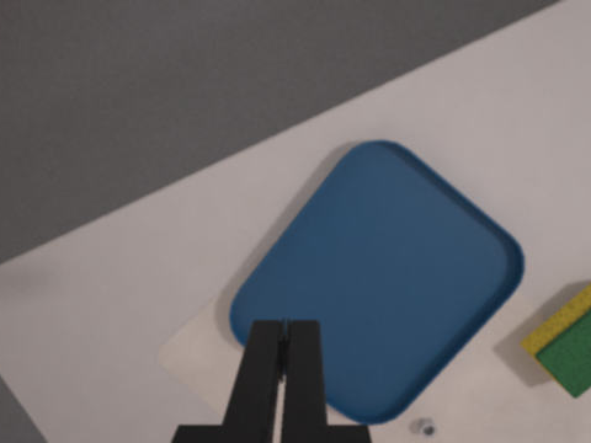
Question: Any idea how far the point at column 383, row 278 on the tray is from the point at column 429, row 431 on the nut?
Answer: around 17.1 cm

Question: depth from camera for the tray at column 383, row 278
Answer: around 32.9 cm

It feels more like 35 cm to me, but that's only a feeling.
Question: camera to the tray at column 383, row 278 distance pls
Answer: around 32.9 cm

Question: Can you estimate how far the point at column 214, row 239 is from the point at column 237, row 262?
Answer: around 2.9 cm

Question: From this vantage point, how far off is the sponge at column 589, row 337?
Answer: around 31.2 cm

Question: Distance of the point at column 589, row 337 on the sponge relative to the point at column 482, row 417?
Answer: around 12.9 cm

